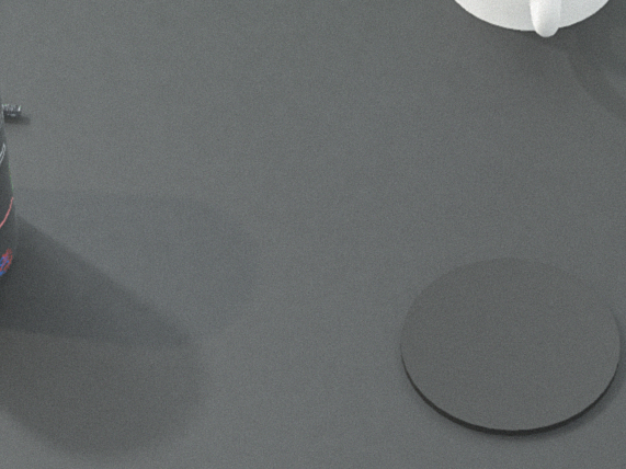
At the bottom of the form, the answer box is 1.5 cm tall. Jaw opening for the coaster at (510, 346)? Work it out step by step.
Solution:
Distance ≈ 132.2 cm
Endpoints: (401, 337), (619, 356)
Apparent size = √((619 − 401)² + (356 − 337)²) = 219 px
Focal length ≈ 3190 px
Real size = distance × apparent size ÷ focal length = 132.2 × 219 ÷ 3190 = 9.1 cm
